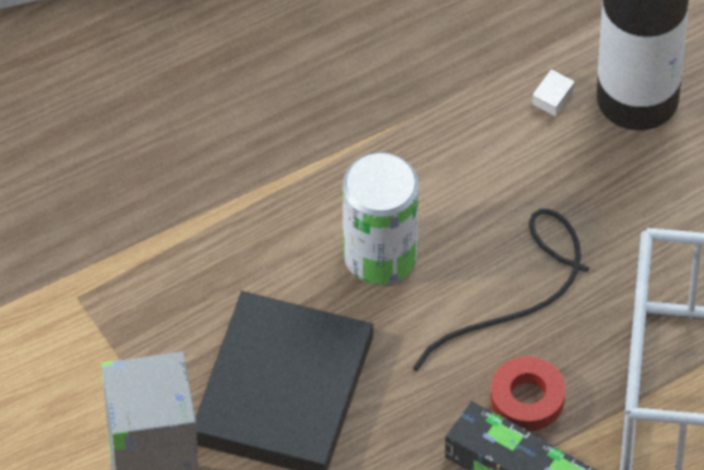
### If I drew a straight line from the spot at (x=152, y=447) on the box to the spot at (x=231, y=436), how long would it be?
0.17 m.

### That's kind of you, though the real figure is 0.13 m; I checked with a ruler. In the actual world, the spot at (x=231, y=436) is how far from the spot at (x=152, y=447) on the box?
0.13 m.

